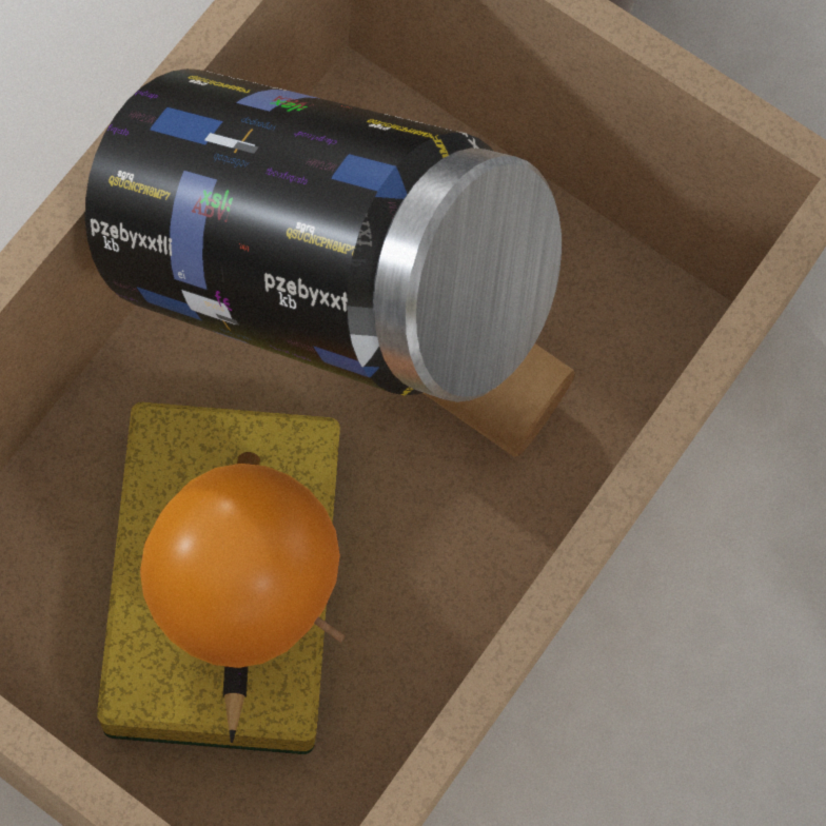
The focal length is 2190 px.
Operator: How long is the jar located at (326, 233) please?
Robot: 14.3 cm
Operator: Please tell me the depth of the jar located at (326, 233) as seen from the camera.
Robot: 59.8 cm
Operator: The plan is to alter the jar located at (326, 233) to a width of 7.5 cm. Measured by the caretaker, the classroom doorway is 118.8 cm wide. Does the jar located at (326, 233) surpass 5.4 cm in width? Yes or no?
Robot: Yes
